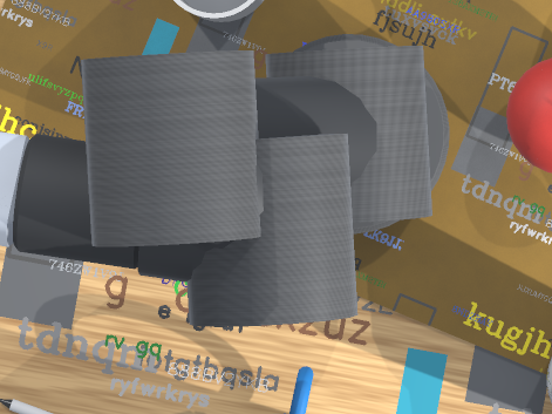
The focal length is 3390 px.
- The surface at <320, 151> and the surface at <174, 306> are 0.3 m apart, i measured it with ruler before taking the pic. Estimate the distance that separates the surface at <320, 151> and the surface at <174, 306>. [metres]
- I get 0.3 m.
